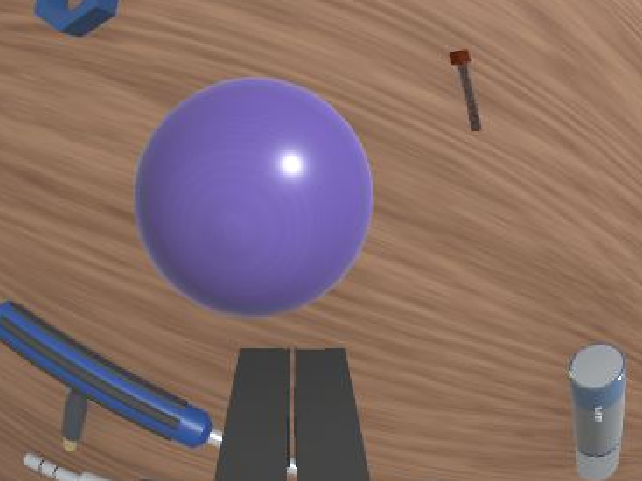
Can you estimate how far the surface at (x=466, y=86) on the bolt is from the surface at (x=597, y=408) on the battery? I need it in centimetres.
A straight line from the surface at (x=597, y=408) on the battery to the surface at (x=466, y=86) on the bolt would be 11 cm long.
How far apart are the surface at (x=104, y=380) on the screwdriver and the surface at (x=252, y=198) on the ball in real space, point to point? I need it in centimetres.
The surface at (x=104, y=380) on the screwdriver and the surface at (x=252, y=198) on the ball are 8.4 cm apart.
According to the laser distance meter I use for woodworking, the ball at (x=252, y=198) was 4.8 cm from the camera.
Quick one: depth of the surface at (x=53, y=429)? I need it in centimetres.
The z-distance from the camera to the surface at (x=53, y=429) is 11.7 cm.
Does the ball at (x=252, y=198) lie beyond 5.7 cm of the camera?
no
